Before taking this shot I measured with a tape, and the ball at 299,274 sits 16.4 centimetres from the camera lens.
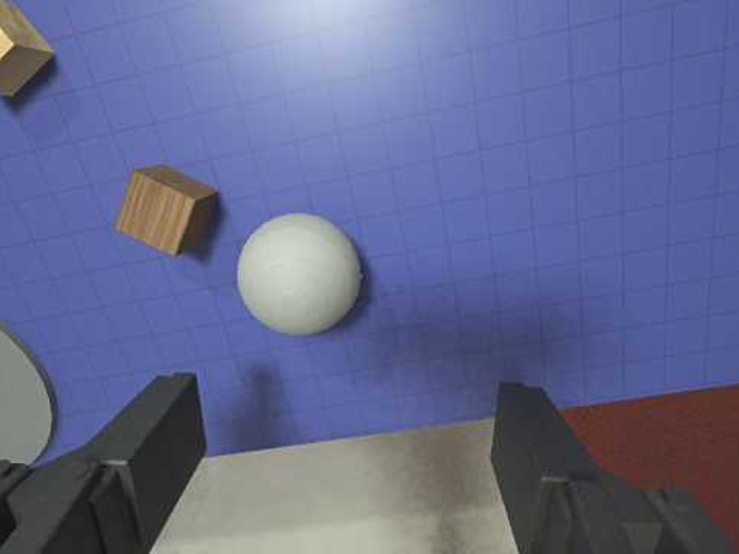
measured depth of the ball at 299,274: 16.4 centimetres
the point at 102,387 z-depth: 24.7 centimetres
